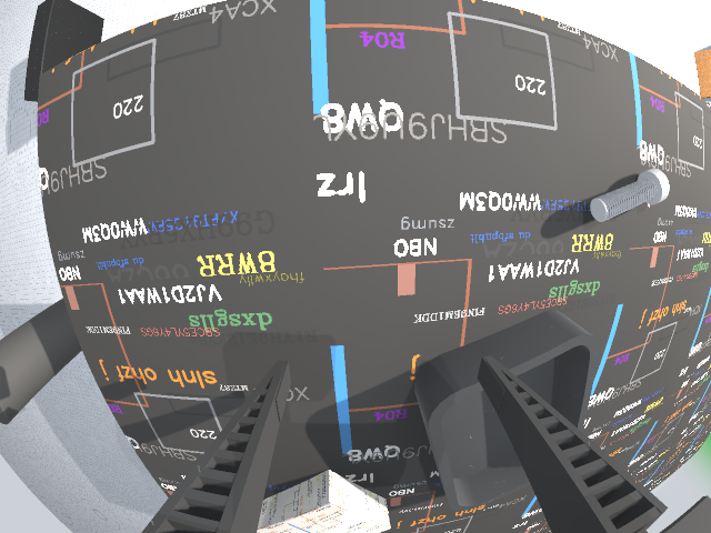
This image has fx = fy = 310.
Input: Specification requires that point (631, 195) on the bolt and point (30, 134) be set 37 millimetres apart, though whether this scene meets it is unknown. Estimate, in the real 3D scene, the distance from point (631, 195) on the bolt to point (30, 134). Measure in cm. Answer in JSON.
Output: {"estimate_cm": 183.3}
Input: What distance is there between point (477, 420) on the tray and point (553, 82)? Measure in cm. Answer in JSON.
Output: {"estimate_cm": 23.6}
